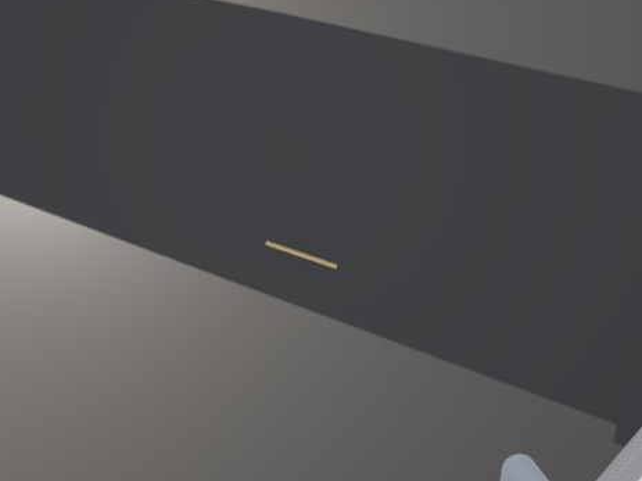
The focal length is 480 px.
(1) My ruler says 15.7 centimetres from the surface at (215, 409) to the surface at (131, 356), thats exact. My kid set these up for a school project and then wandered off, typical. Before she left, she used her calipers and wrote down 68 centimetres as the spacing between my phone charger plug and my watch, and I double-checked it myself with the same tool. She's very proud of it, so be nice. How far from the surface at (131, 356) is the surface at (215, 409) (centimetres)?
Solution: 15.7cm
